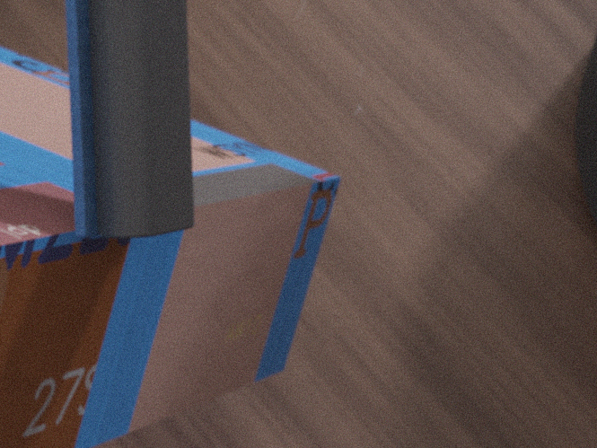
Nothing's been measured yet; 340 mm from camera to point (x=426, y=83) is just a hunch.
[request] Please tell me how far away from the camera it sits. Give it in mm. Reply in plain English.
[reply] The camera sees point (x=426, y=83) at a depth of 428 mm.
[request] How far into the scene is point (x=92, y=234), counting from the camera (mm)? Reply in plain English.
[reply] Seen from the camera, point (x=92, y=234) lies at a depth of 255 mm.
